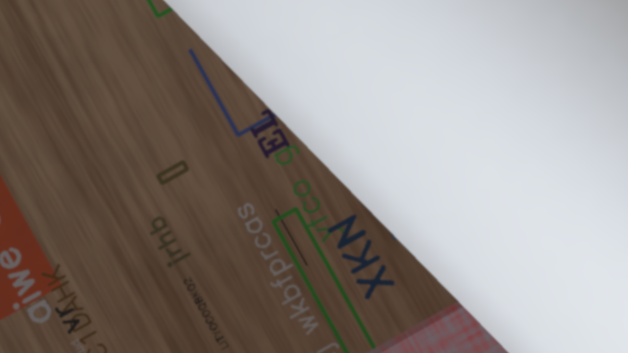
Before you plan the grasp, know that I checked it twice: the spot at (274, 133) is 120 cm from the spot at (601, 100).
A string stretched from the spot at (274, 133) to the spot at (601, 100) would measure 120 cm.
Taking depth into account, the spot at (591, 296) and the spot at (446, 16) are 4 cm apart.
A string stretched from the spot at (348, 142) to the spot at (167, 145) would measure 118 cm.
